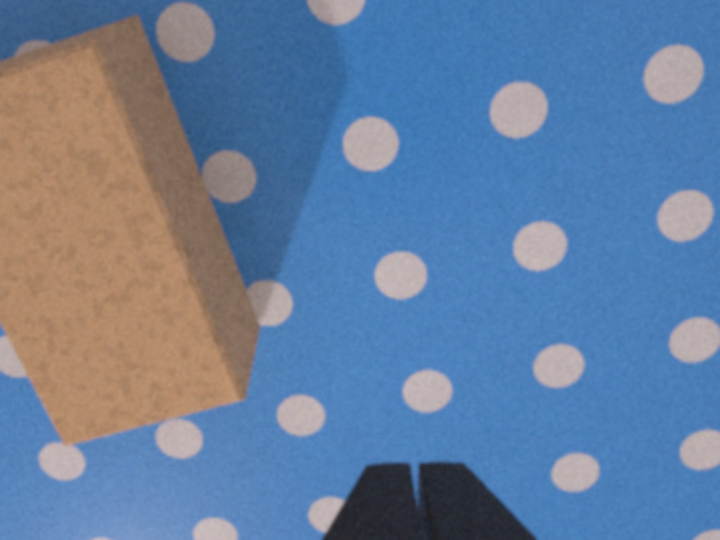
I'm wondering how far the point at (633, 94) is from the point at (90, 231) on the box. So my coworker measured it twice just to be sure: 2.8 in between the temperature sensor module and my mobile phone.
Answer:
Close to 3.6 in.
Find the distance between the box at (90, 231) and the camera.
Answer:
That's 4.9 in.
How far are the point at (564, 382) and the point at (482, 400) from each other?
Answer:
Roughly 0.6 in in a straight line.
